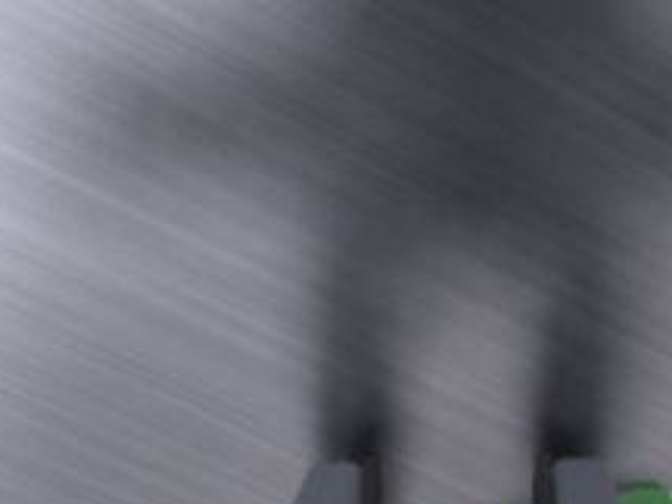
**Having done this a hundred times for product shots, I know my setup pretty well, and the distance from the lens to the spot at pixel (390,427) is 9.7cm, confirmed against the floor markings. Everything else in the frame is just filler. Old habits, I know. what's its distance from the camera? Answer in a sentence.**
The spot at pixel (390,427) sits 9.7cm from the camera.

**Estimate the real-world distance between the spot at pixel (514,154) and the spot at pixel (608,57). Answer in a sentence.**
A straight line from the spot at pixel (514,154) to the spot at pixel (608,57) would be 0.9cm long.

